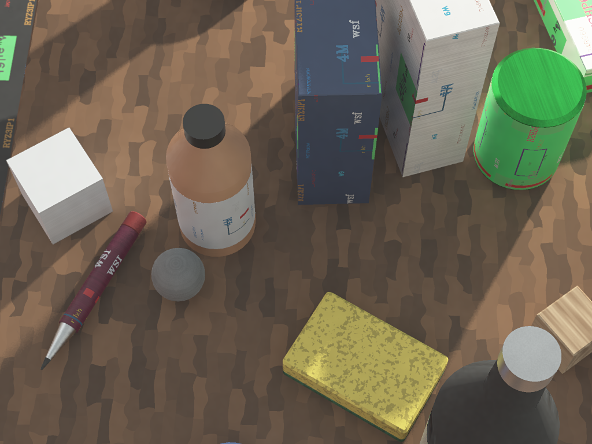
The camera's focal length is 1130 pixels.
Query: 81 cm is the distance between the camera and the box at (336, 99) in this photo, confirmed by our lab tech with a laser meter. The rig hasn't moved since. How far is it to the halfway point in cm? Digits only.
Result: 40.5
